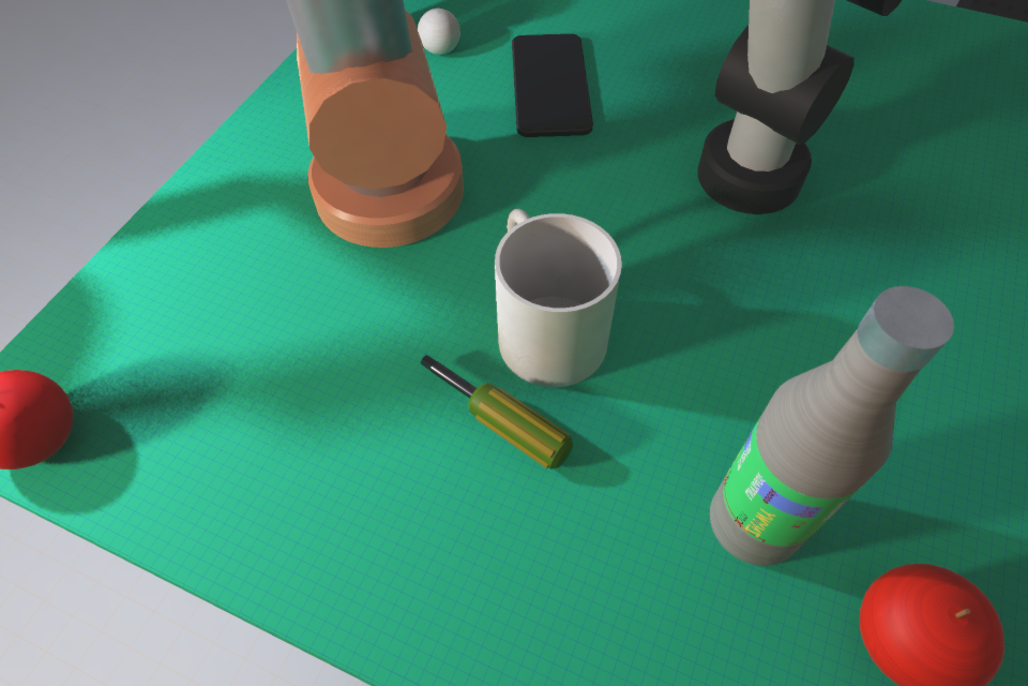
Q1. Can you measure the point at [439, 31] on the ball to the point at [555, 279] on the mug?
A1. 0.32 m.

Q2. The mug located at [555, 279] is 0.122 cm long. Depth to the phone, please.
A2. 0.71 m.

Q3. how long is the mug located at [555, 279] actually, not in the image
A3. It looks closer to 0.122 m, so I'd double-check that 0.122 cm.

